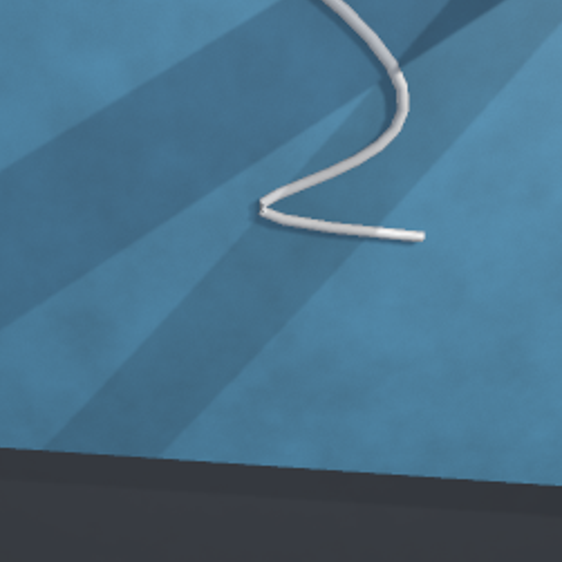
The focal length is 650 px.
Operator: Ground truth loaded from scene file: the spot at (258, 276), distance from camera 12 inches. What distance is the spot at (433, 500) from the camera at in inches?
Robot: That's 37.8 inches.
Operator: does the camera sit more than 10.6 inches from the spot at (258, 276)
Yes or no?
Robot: yes
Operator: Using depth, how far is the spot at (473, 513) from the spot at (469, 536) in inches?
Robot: Straight line: 1.8 inches.
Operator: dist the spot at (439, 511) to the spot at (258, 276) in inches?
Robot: It comes to 31 inches.
